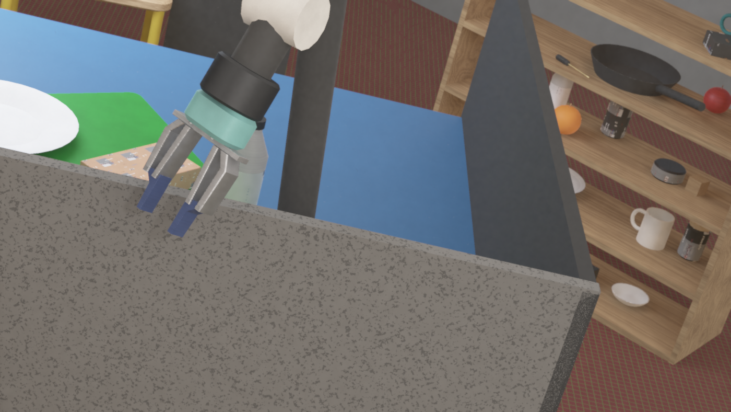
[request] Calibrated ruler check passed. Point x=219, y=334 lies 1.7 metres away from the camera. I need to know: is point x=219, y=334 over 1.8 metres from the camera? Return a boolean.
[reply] False
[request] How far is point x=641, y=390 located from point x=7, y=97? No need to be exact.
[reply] About 1.8 metres
